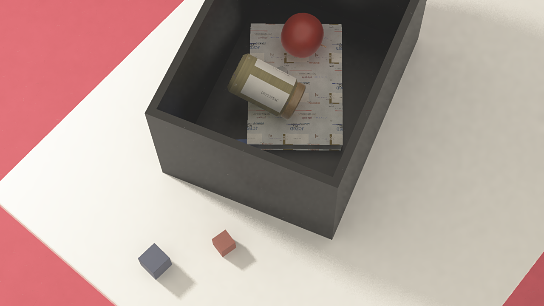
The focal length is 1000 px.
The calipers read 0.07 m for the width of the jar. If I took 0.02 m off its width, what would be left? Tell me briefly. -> That would be 0.05 m.
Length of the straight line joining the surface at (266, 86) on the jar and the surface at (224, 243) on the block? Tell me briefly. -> It comes to 0.26 m.
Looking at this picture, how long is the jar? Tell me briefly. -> 0.12 m end to end.
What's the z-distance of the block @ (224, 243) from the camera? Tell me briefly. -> The camera is 1.61 m from the block @ (224, 243).
